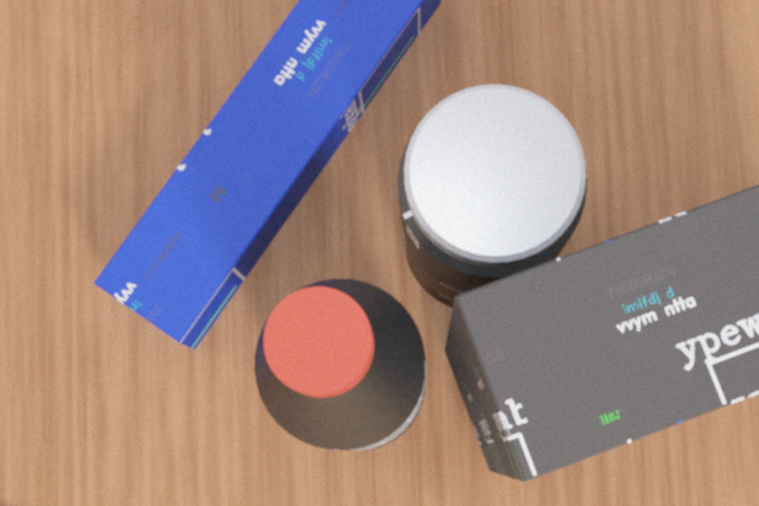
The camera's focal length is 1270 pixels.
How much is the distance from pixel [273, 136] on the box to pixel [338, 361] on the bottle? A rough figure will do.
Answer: Approx. 23 cm
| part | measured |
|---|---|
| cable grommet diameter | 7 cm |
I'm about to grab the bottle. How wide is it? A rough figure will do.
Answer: Approx. 6 cm
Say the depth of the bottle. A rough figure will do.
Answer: Approx. 35 cm
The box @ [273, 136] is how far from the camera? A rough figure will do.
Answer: Approx. 56 cm
